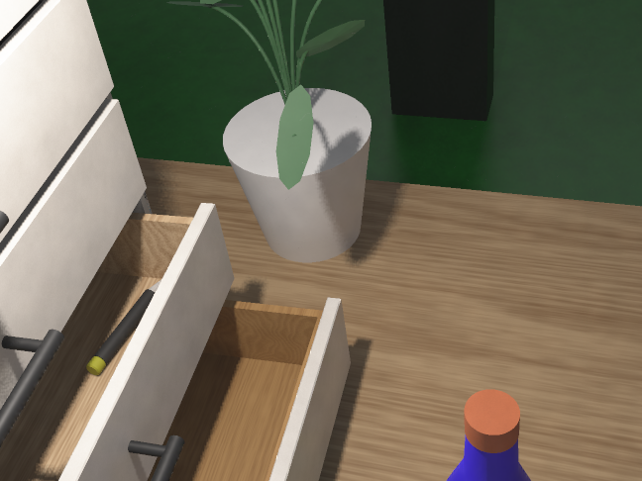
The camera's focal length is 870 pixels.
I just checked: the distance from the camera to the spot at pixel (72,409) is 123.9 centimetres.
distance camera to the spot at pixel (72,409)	123.9 centimetres
